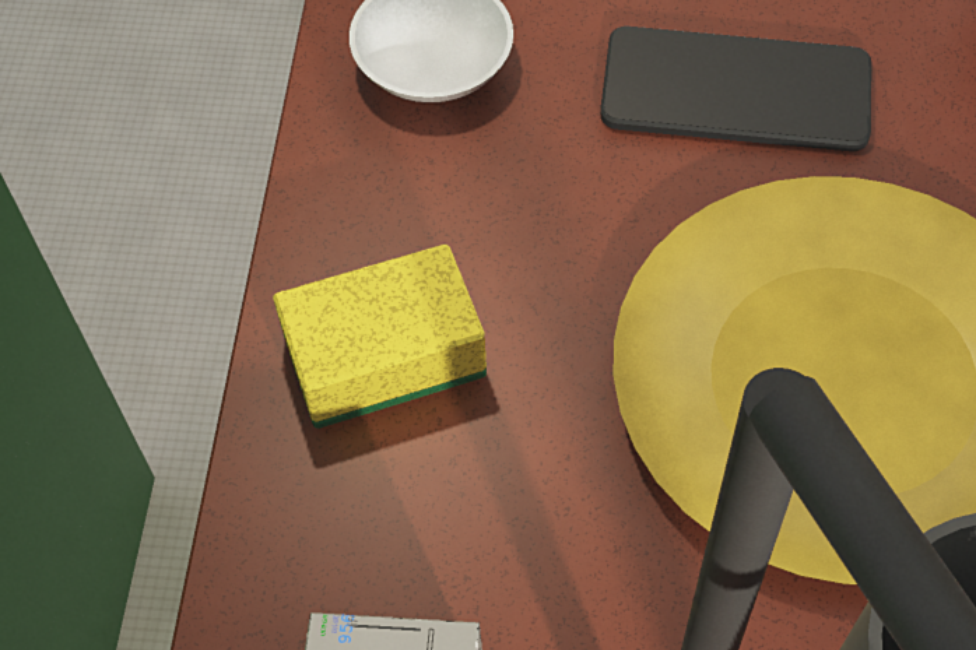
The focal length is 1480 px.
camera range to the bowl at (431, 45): 0.828 m
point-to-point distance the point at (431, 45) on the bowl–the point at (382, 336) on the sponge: 0.216 m
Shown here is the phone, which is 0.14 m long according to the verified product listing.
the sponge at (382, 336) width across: 0.085 m
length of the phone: 0.14 m
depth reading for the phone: 0.78 m
